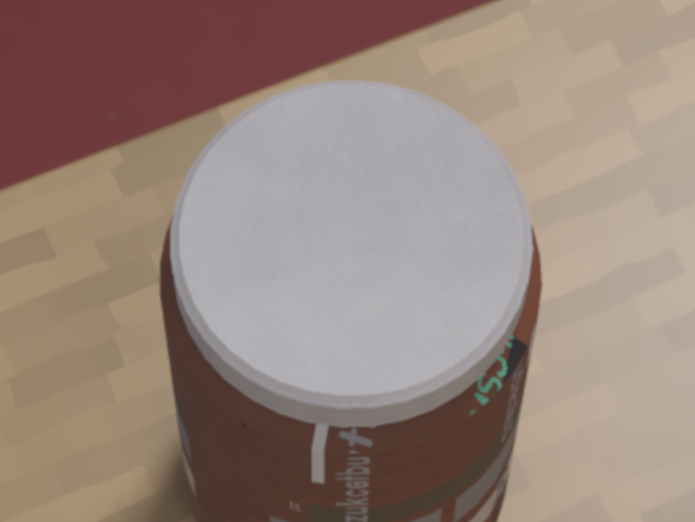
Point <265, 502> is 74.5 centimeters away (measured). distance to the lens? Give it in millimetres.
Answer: 745mm.
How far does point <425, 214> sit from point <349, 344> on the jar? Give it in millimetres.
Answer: 42mm.
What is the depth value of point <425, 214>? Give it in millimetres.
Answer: 696mm.
